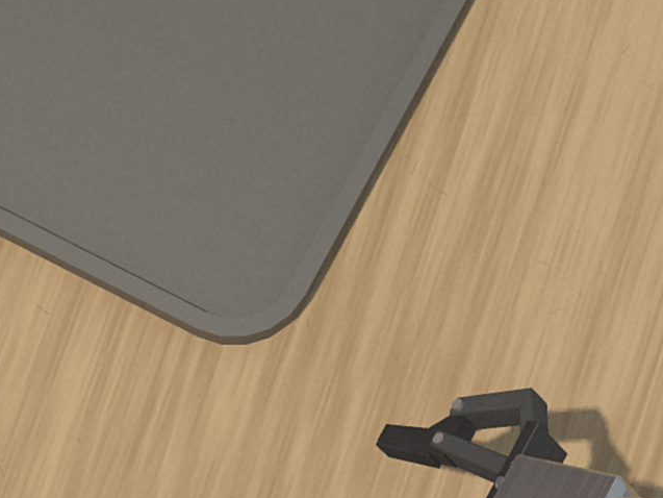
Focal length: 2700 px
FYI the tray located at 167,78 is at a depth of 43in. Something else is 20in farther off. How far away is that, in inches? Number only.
63
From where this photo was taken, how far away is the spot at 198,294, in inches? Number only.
42
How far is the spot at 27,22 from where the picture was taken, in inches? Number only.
43.3
